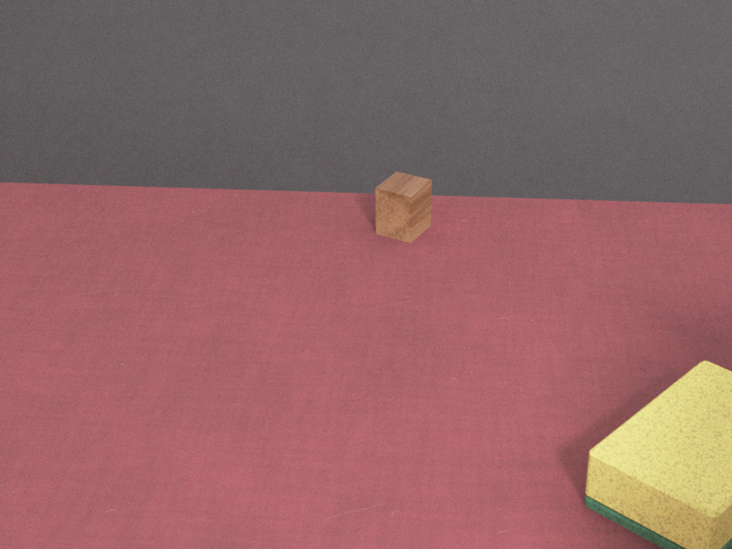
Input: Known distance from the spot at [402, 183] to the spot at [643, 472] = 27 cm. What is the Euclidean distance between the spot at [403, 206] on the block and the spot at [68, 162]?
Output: 41.4 cm.
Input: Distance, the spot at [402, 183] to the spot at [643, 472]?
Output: 27 cm.
